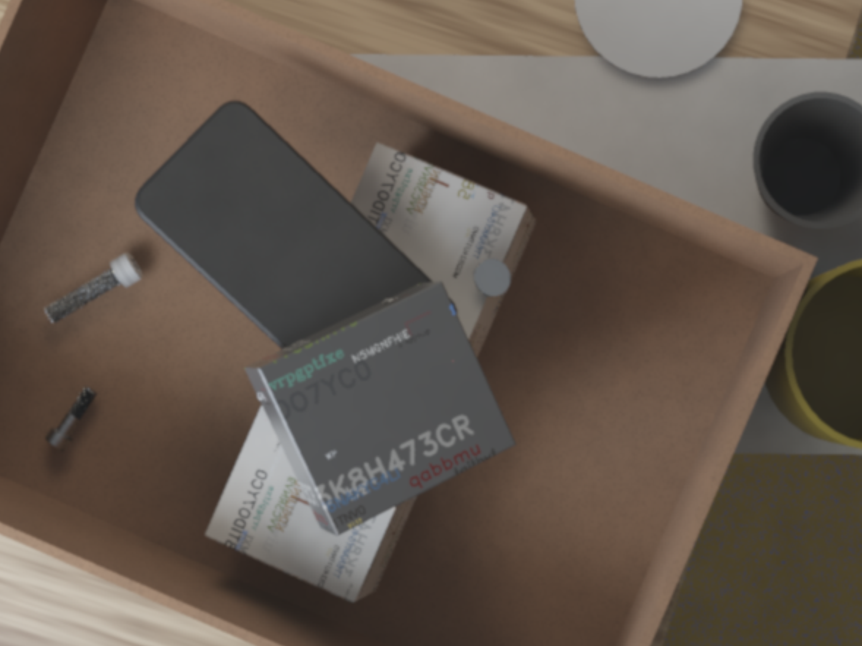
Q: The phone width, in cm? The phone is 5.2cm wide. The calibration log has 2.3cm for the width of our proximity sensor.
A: 5.2 cm
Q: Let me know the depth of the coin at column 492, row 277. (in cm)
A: ~64.8 cm
